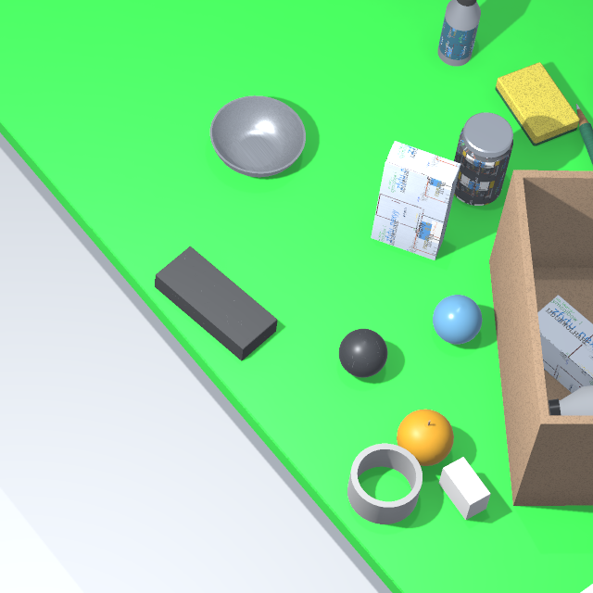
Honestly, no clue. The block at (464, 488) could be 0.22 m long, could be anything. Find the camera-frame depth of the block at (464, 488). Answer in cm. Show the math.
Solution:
Real size ≈ 7.3 cm
Edges: (448, 465), (481, 511)
Apparent size = sqrt((481 - 448)^2 + (511 - 465)^2) = 57 px
Focal length ≈ 2430 px
Distance = focal length * real size / apparent size = 2430 * 7.3 / 57 = 311.2 cm
